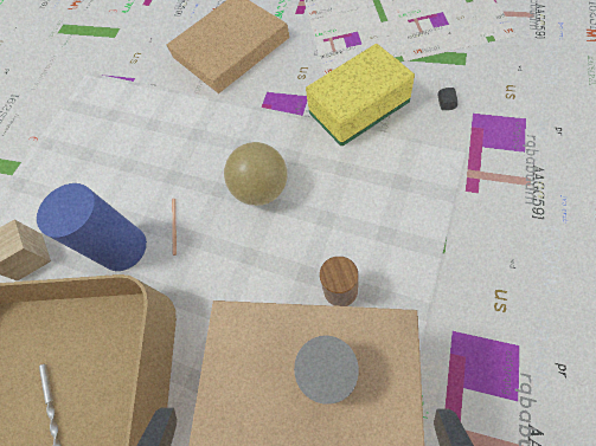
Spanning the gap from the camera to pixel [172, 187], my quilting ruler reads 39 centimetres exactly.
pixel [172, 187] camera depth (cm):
39
